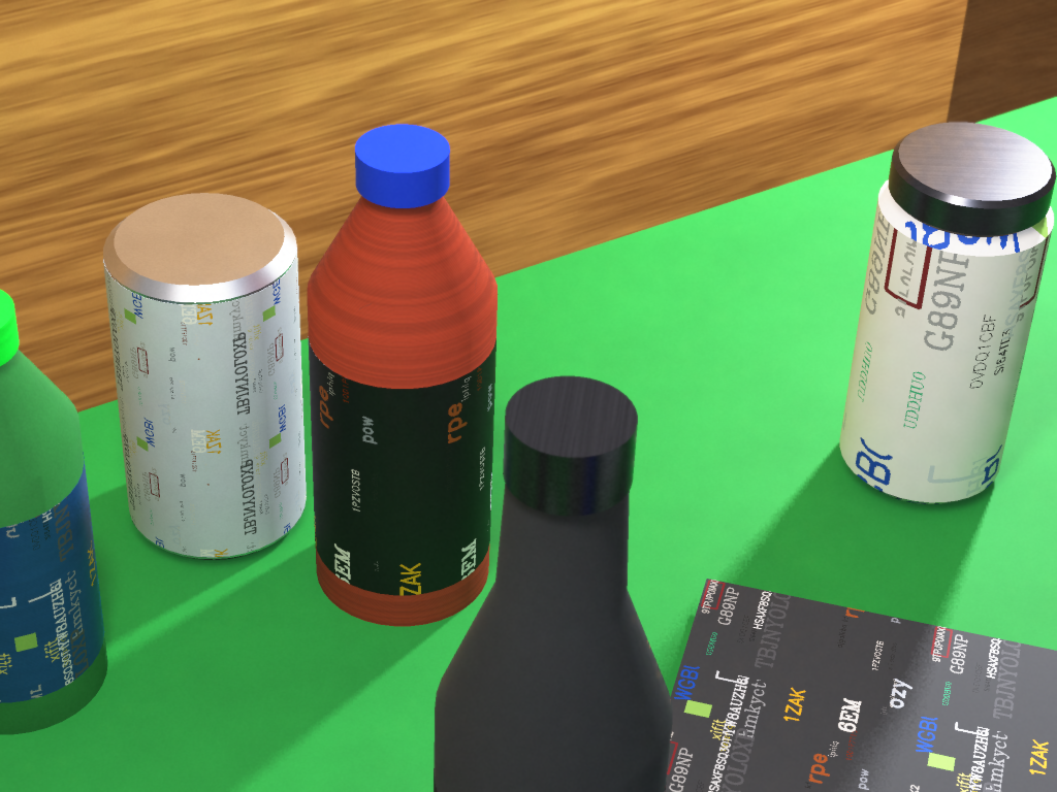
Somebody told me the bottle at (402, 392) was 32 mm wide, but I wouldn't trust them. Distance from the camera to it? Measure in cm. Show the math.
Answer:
Actual span ≈ 6.2 cm
Opposite edges: (310, 375), (494, 375)
Span in the image = 494 - 310 = 184 px
Focal length ≈ 2120 px
Distance = focal length * actual span / span in the image = 2120 * 6.2 / 184 = 71.4 cm
